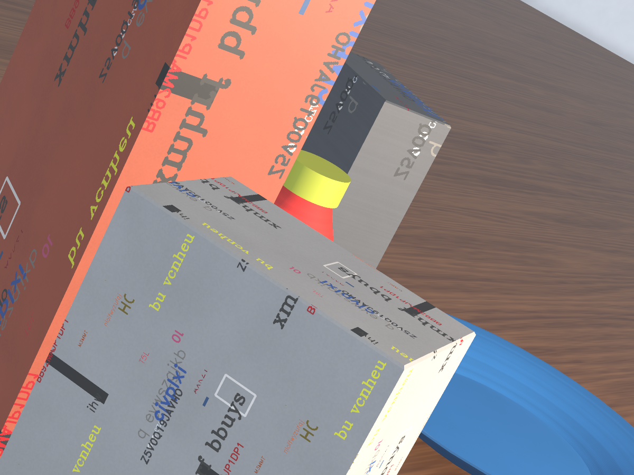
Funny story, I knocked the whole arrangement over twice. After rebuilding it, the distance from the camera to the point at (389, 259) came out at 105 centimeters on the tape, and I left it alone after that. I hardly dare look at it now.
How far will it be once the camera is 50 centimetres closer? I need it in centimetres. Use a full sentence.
It works out to 55 centimetres.
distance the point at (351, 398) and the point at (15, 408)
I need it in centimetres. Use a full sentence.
The straight-line distance between the point at (351, 398) and the point at (15, 408) is 17.8 centimetres.
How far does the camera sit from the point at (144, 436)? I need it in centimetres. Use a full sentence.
The distance from the camera to the point at (144, 436) is 39.9 centimetres.
